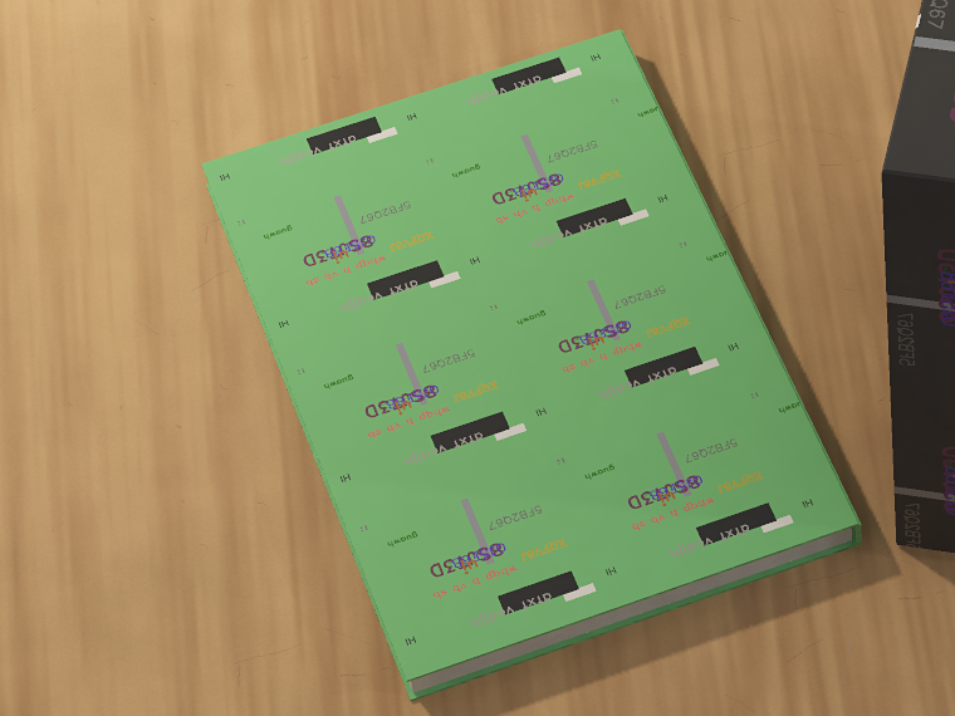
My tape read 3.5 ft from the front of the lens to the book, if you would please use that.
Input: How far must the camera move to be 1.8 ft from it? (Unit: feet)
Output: 1.7 ft.
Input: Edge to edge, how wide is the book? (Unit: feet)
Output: ~0.4 ft.
